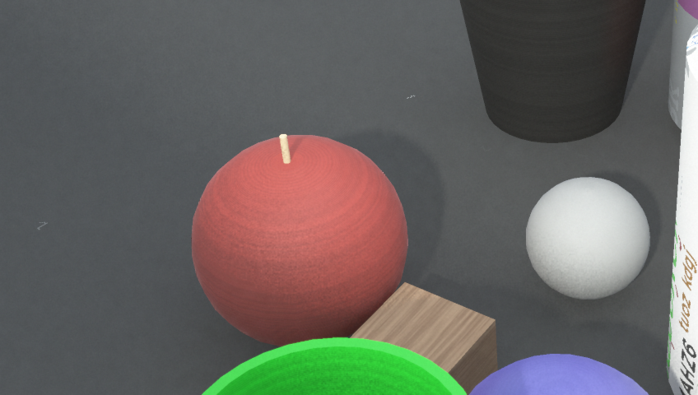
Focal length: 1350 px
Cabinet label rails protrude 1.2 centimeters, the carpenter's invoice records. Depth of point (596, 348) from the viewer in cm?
46.1 centimeters
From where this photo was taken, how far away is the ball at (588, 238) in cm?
45.2 centimeters
